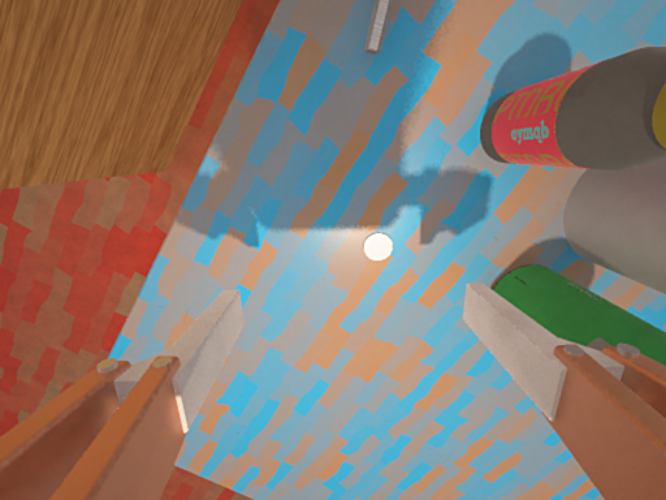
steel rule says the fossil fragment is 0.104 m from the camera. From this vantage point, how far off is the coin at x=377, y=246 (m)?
Approximately 0.21 m.
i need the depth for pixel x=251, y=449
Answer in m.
Approximately 0.279 m.
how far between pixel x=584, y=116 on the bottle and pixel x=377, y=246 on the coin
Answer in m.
Approximately 0.128 m.
